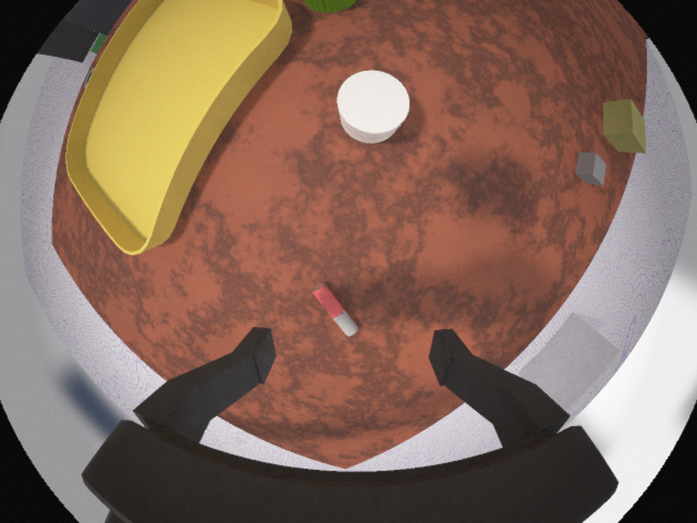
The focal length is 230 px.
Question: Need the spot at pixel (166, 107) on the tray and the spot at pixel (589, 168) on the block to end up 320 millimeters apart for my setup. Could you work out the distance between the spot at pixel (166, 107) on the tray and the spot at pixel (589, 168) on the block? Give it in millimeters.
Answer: 358 millimeters

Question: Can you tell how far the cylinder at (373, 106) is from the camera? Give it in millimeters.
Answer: 101 millimeters

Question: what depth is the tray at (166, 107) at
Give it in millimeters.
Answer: 117 millimeters

